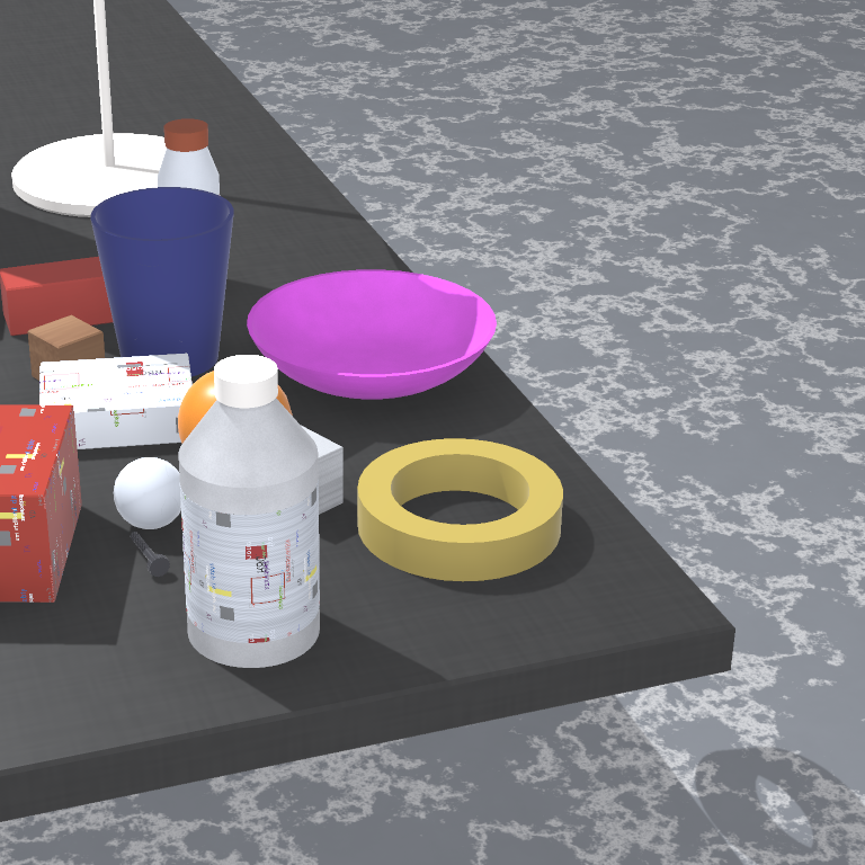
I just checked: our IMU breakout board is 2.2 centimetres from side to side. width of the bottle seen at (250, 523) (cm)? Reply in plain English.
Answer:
6.5 centimetres, roughly.
